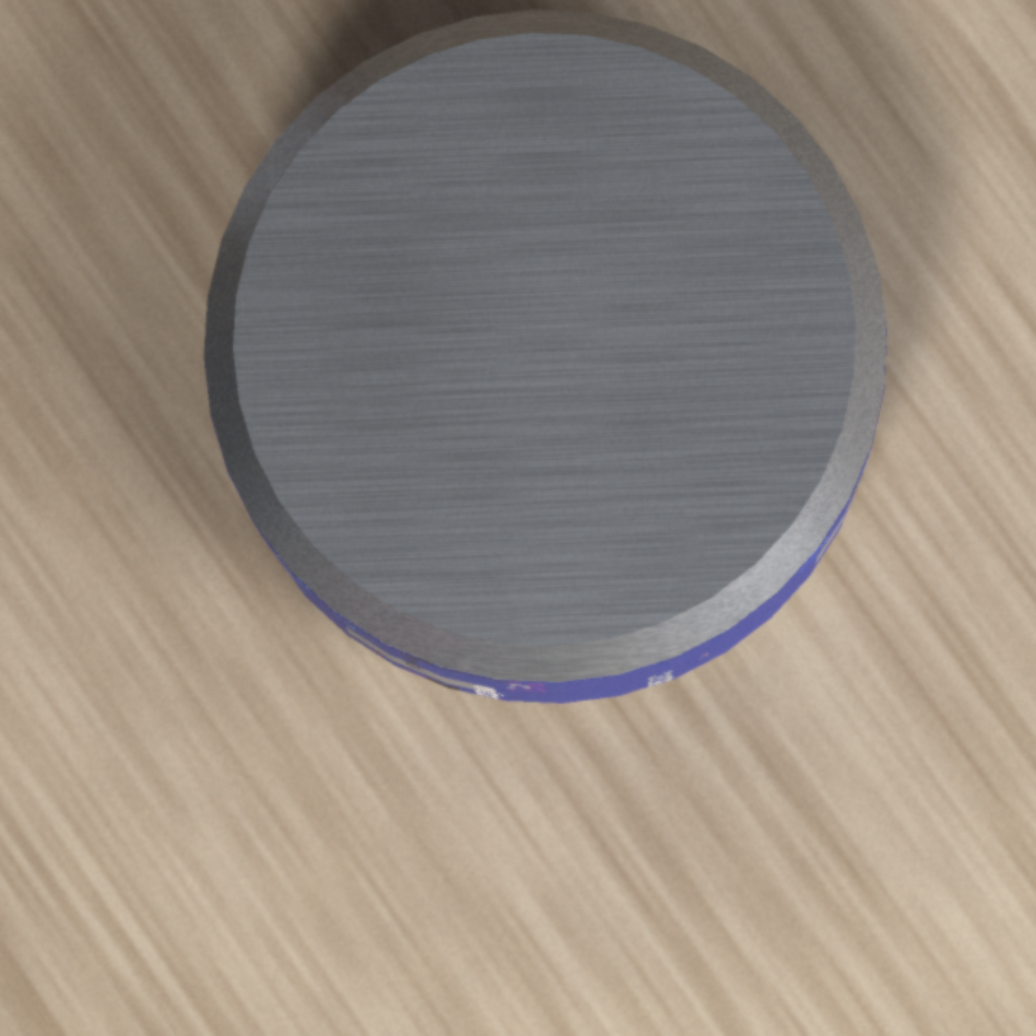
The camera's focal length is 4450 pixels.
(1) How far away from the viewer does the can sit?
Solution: about 55 centimeters
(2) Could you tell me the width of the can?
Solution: about 8.4 centimeters
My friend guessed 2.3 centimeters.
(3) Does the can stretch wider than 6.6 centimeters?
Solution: yes
